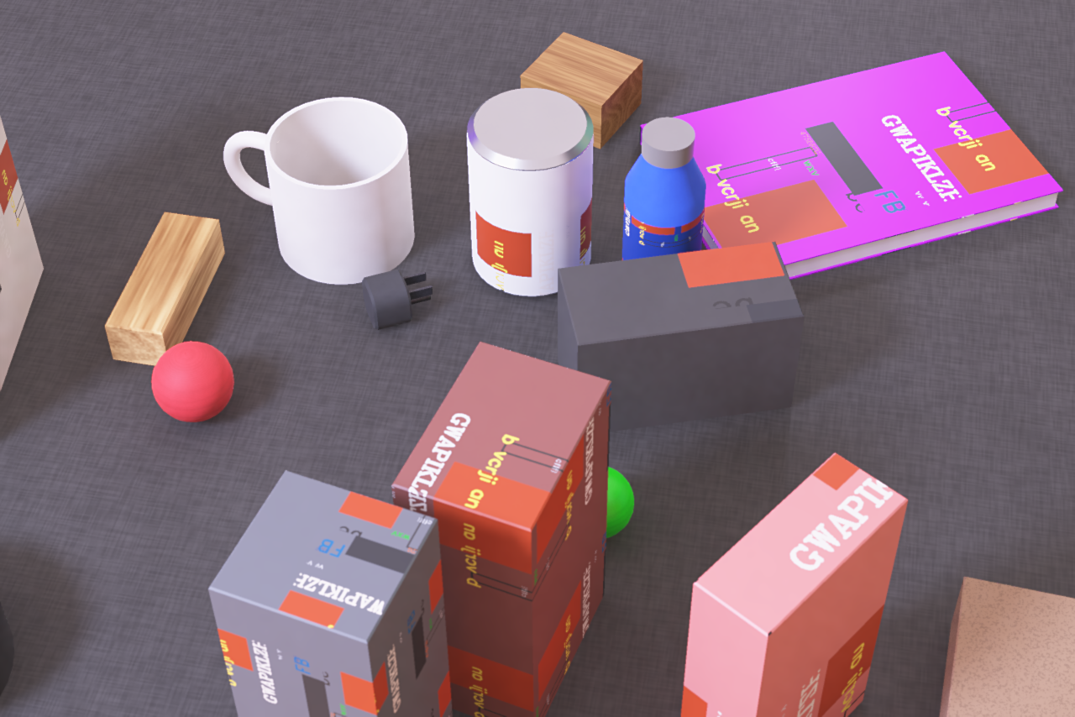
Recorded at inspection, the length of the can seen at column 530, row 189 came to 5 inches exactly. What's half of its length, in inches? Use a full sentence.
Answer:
It works out to 2.5 inches.
